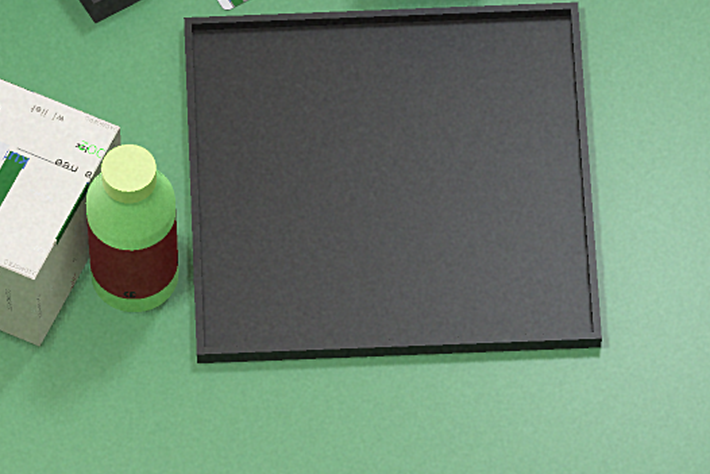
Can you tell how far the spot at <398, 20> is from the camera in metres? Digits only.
4.06
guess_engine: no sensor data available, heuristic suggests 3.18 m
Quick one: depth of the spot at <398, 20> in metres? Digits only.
4.06
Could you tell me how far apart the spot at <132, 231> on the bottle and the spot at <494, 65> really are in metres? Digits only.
0.27
